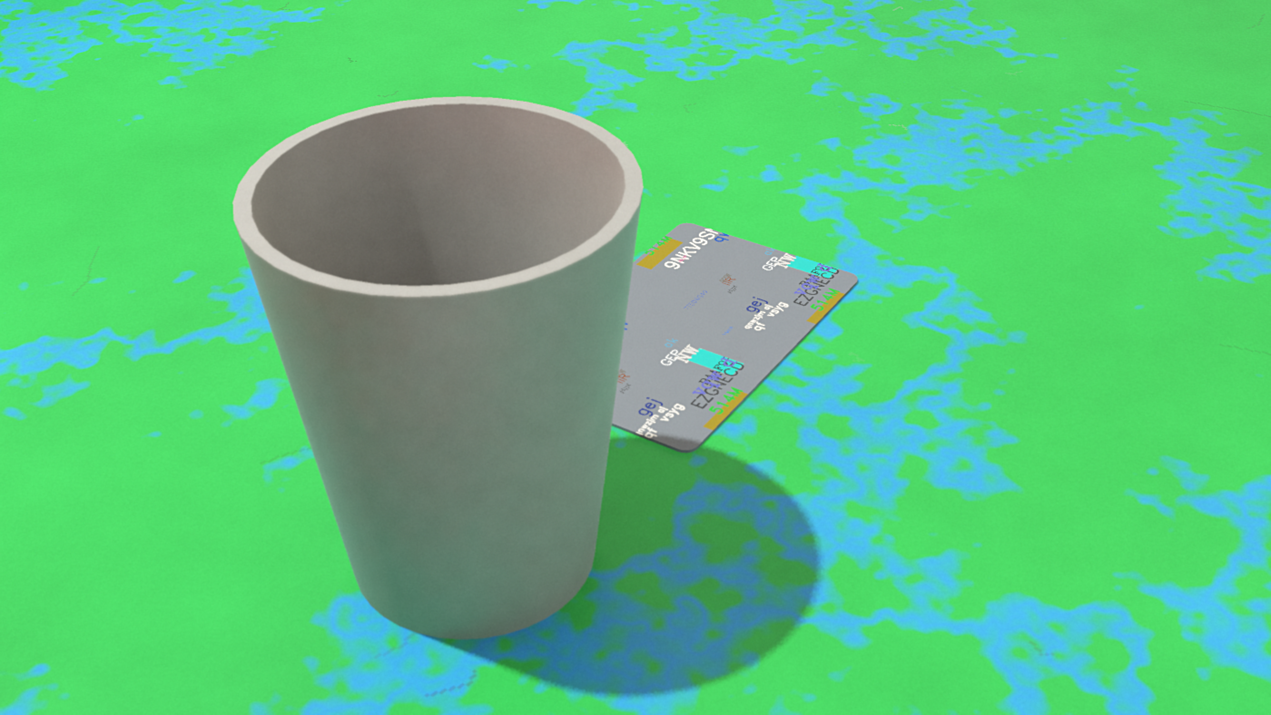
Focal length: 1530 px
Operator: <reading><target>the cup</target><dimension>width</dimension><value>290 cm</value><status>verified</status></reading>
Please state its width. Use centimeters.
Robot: That 290 cm doesn't fit this picture. I'd estimate 6 cm.
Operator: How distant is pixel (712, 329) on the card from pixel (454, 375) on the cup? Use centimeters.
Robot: 13.9 cm
